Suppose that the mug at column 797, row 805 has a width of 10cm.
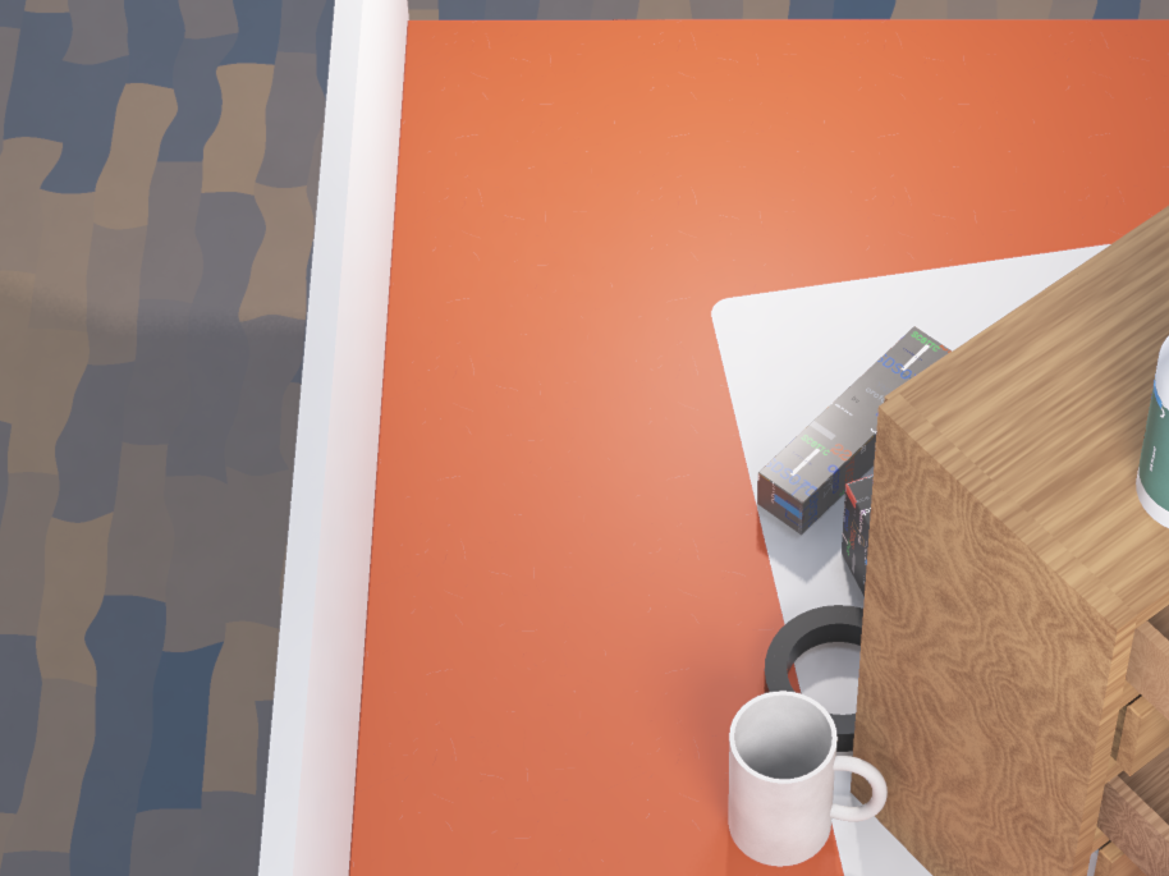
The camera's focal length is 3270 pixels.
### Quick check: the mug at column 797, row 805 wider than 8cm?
Yes.

